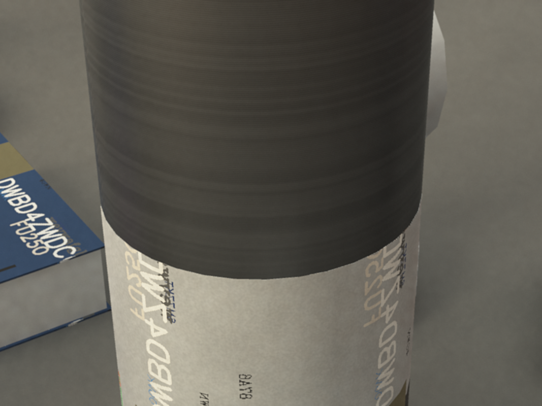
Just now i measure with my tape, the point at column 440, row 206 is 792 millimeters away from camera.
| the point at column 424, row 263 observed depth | 737 millimeters. |
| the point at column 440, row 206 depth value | 792 millimeters. |
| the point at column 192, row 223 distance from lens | 370 millimeters. |
